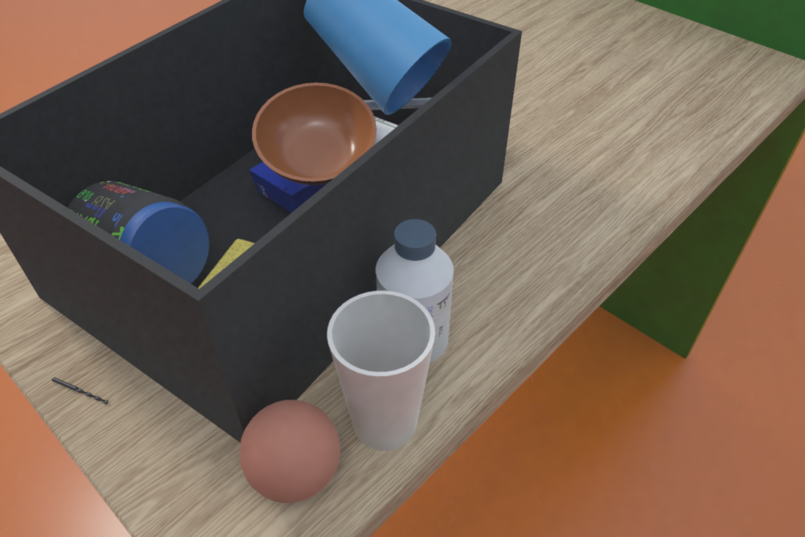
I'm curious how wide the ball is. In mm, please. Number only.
65
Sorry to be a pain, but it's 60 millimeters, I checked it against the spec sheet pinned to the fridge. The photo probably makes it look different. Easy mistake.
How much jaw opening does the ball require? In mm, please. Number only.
60
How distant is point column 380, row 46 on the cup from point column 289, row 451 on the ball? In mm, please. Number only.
289
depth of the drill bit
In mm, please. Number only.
488
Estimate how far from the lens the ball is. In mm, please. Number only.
393
